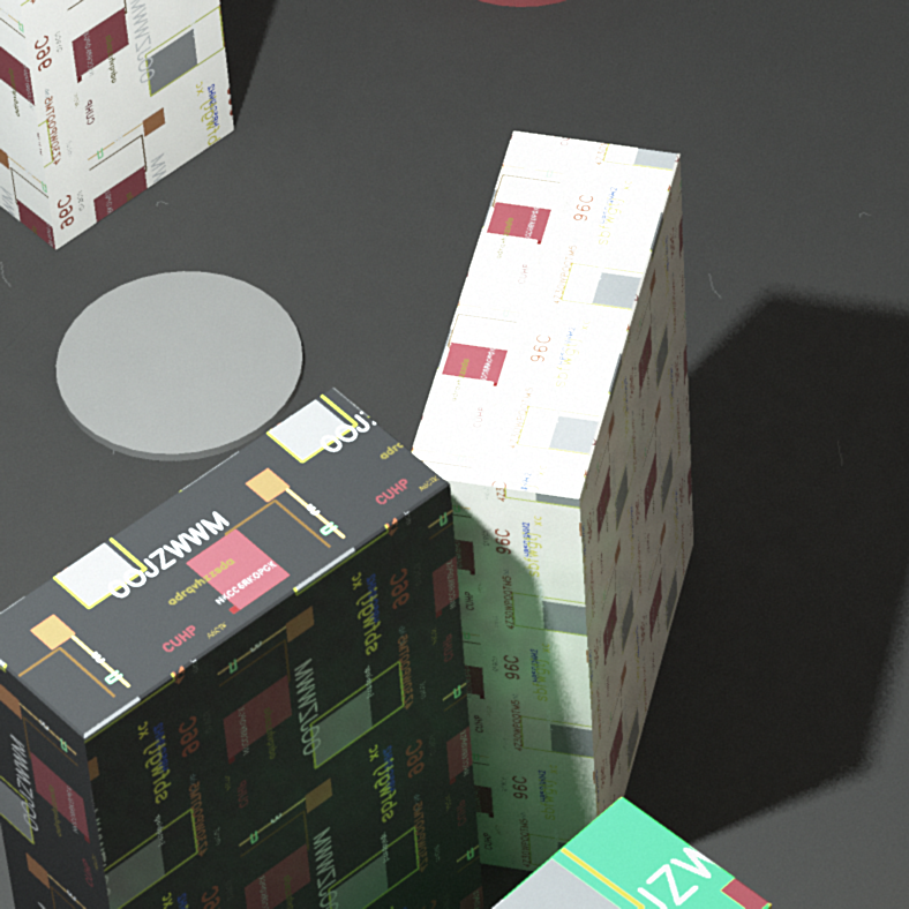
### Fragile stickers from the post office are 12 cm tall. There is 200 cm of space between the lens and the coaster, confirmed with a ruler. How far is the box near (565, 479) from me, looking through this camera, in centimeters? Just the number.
174

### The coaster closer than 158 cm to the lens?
no

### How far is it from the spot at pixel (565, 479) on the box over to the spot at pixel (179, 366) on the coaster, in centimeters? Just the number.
30

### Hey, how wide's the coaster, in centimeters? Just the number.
8

